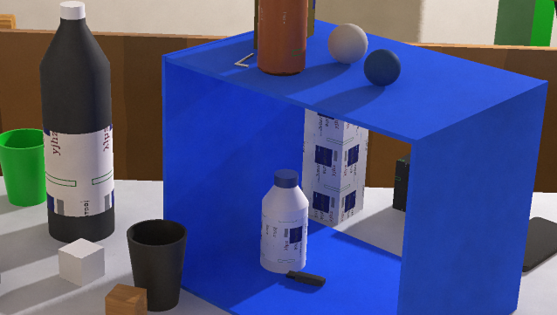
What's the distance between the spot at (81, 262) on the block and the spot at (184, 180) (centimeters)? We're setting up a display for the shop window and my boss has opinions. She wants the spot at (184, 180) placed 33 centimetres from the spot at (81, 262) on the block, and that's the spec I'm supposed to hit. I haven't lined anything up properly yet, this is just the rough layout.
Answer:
Estimated: 15.8 centimetres.
